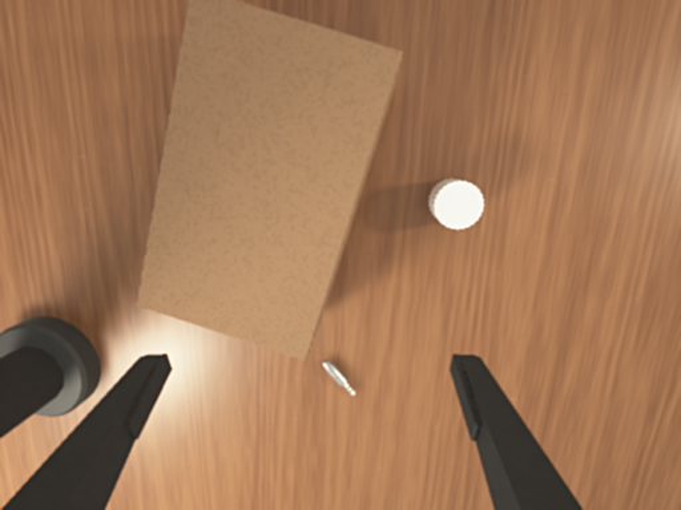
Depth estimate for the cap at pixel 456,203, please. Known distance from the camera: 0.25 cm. 0.25 cm can't be right. It looks like about 0.246 m.
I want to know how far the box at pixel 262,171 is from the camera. around 0.208 m
